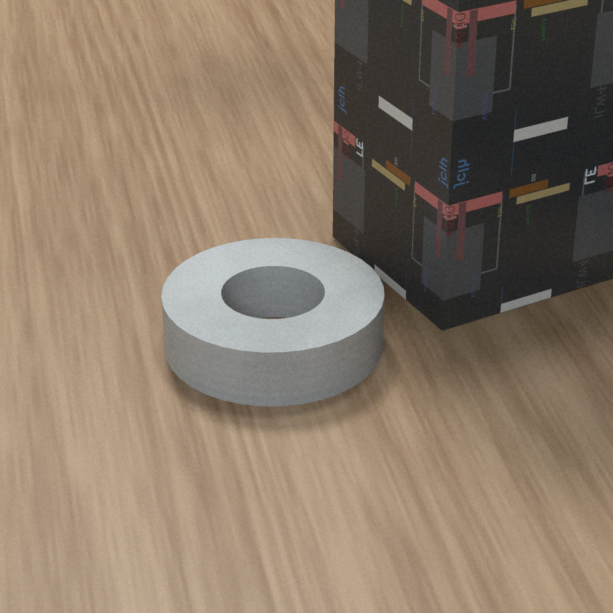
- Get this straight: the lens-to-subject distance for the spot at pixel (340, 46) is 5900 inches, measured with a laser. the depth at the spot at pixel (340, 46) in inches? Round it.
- 5900 inches can't be right. It looks like about 20 inches.
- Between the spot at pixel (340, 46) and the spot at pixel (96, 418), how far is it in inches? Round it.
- I get 6 inches.
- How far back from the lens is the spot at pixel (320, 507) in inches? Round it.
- Somewhere near 16 inches.
